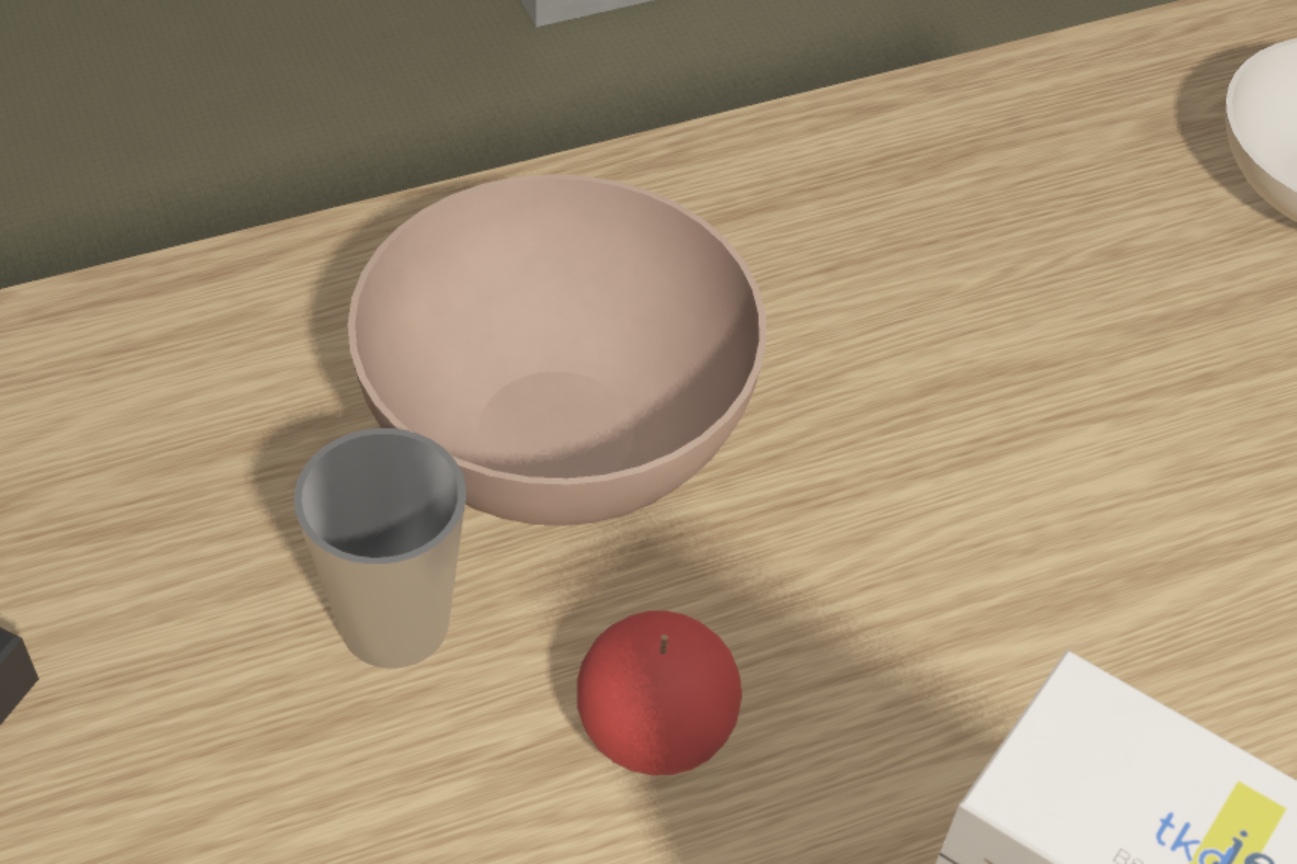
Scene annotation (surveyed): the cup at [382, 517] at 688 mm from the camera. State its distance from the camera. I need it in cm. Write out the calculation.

Distance from the camera ≈ 68.8 cm (given)
No estimate is needed, so the answer is 68.8 cm.
